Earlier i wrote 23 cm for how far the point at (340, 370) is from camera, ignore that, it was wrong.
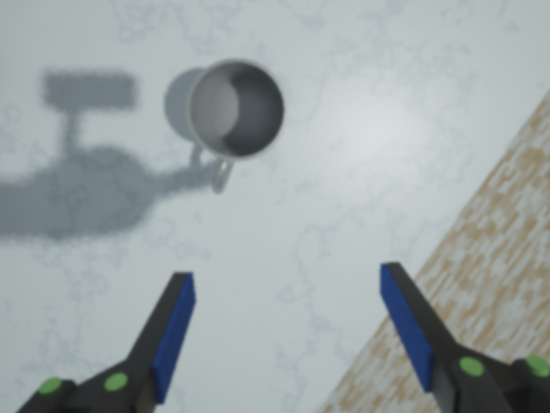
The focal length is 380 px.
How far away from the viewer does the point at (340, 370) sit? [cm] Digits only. 44.1
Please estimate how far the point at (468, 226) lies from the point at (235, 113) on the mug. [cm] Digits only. 109
